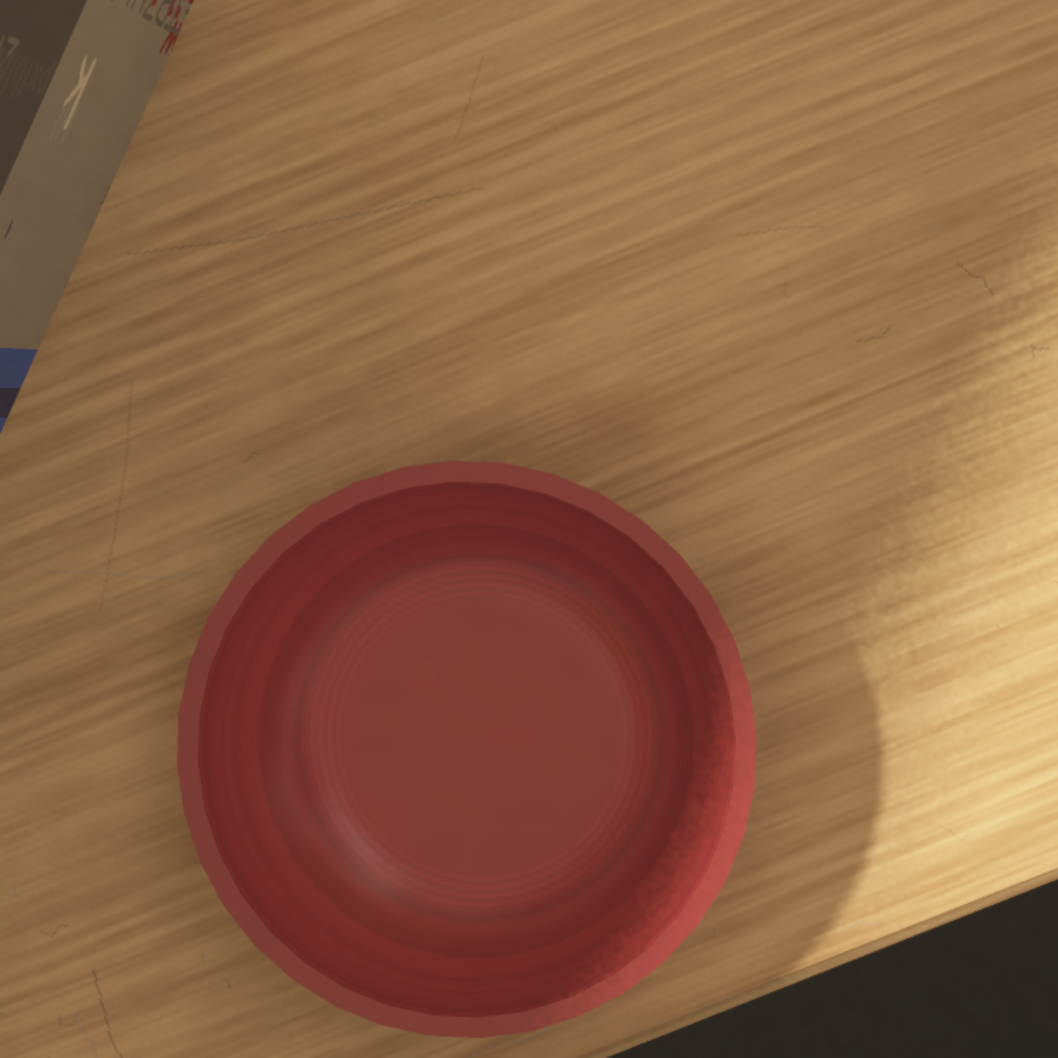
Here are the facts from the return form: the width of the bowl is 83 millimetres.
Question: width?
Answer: The true width of the bowl is 83 millimetres.

